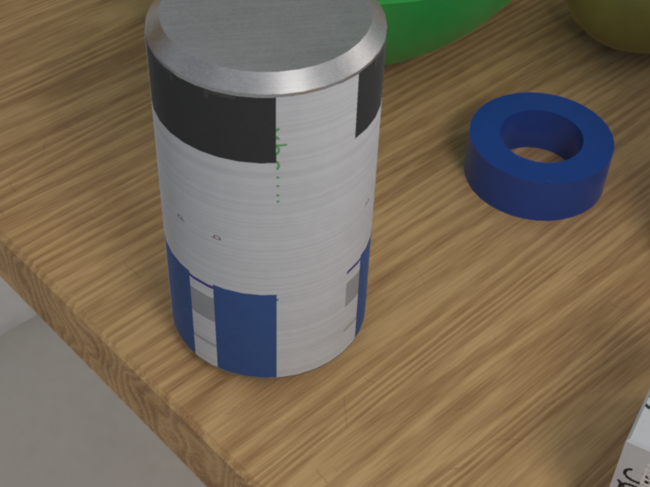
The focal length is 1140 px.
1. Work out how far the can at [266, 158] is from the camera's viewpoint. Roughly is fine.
12 inches.
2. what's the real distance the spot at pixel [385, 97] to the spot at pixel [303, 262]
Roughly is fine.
7 inches.
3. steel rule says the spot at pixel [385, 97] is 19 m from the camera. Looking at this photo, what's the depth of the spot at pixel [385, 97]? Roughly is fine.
About 19 inches, going by the photo. Is 19 m a typo?
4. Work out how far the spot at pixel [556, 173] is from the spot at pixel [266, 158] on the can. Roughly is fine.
6 inches.
